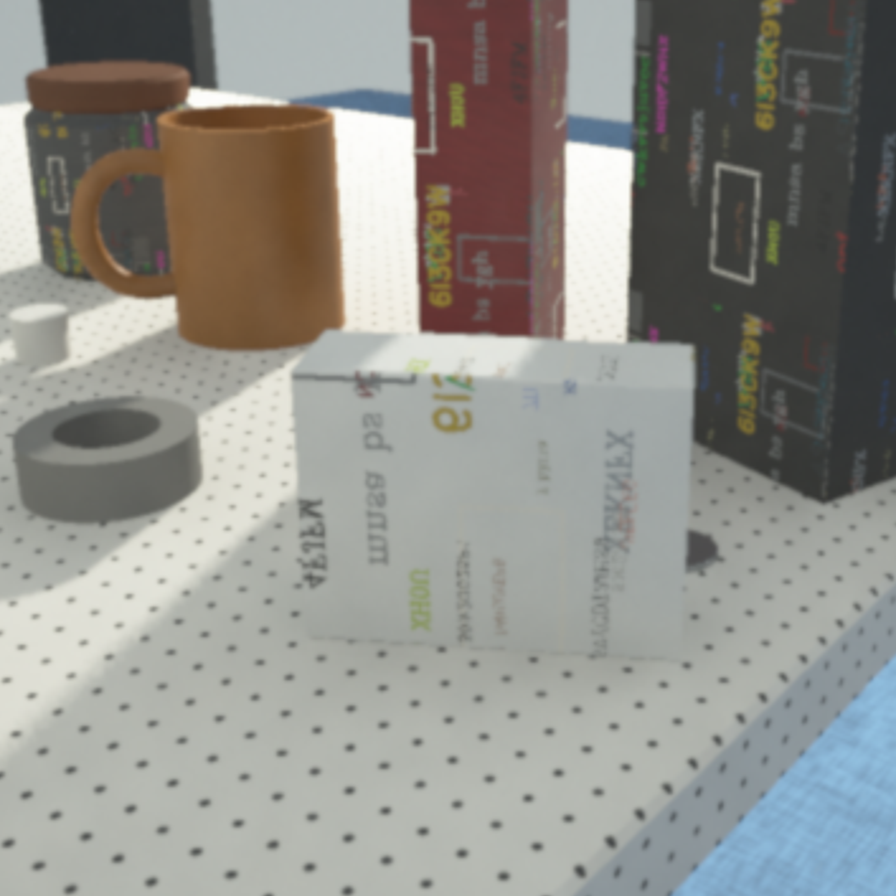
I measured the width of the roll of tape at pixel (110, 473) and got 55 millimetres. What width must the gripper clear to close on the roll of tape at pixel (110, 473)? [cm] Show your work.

Real span = 5.5 cm (given)
So the width is 5.5 cm.
